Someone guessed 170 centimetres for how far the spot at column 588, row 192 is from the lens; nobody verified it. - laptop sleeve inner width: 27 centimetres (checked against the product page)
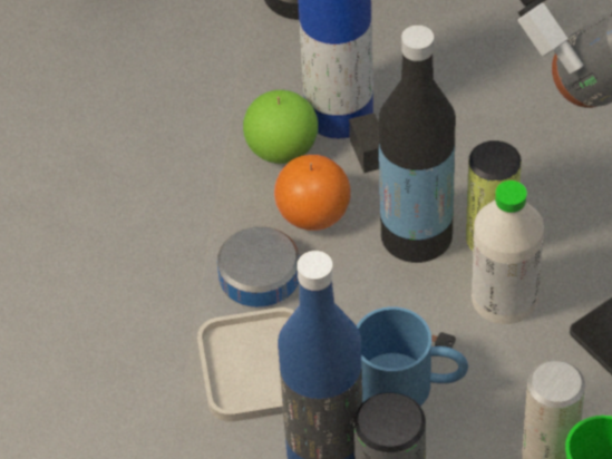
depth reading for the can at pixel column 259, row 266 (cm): 219
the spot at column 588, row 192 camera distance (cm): 228
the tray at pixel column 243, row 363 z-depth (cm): 216
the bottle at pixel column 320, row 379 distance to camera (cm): 193
